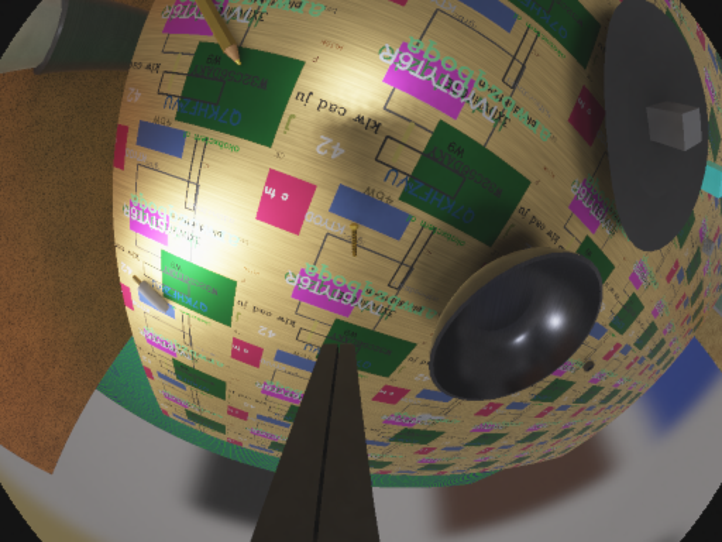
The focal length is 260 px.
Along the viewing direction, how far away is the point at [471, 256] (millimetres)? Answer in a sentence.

Measured from the camera, the point at [471, 256] is 170 millimeters away.

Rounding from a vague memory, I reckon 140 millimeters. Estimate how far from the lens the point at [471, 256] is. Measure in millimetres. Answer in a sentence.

In camera coordinates, the point at [471, 256] has a depth of 170 millimeters.

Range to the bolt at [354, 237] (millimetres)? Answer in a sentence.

Seen from the camera, the bolt at [354, 237] lies at a depth of 161 millimeters.

